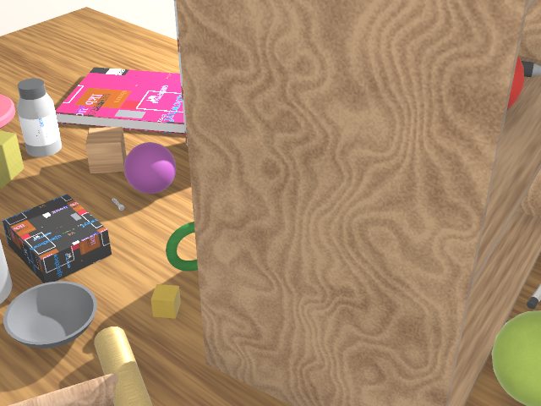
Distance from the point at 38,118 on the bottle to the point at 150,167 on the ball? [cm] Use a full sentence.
The segment joining the point at 150,167 on the ball and the point at 38,118 on the bottle has a length of 17.2 cm.
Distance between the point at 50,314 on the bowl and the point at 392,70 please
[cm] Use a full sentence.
A straight line from the point at 50,314 on the bowl to the point at 392,70 would be 41.6 cm long.
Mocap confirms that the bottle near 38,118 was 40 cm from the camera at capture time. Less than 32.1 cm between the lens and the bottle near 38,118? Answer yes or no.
No.
